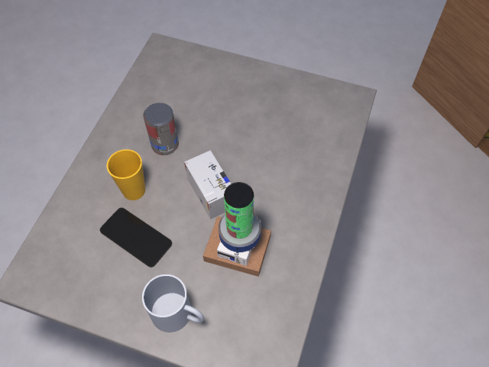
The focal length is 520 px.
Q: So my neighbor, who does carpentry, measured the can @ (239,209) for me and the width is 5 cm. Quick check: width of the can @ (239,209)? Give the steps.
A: Actual size ≈ 5.0 cm (as stated)
So the width is 5.0 cm.
